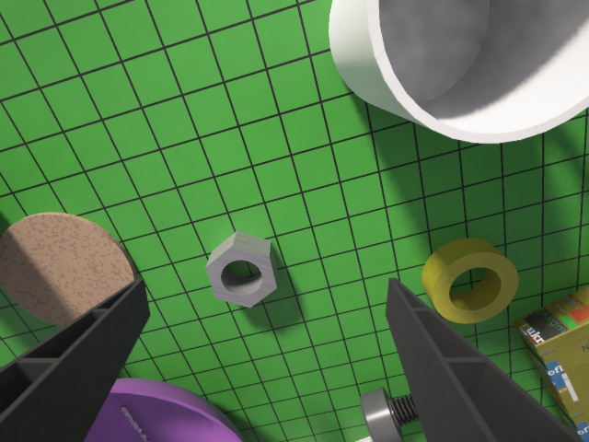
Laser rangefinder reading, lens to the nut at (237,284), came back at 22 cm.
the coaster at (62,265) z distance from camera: 21.9 cm
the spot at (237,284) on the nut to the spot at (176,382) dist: 10.9 cm
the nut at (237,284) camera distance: 22 cm
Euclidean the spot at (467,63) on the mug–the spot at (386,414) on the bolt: 22.4 cm
